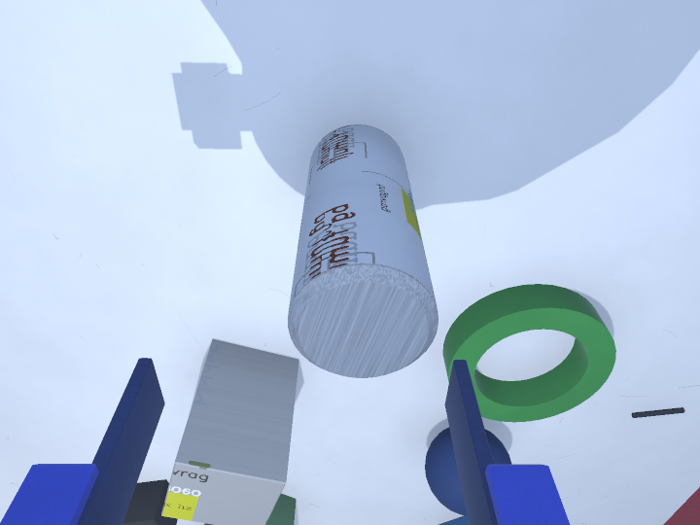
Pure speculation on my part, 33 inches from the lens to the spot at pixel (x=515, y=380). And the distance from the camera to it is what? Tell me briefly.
15 inches or so.
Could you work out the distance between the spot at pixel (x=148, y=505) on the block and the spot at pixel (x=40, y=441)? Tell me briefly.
Just about 4 inches.
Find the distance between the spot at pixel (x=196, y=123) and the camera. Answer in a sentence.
The spot at pixel (x=196, y=123) sits about 11 inches away.
